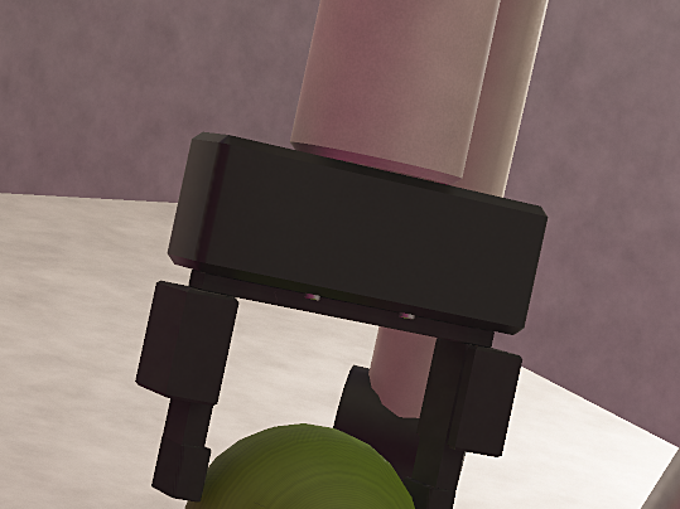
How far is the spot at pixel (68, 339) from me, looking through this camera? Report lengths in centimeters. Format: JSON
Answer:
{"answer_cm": 200}
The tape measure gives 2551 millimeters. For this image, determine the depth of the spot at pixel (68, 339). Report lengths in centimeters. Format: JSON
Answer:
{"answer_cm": 255.1}
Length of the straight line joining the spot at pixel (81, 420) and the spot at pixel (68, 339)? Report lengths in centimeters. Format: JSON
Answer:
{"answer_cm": 27.2}
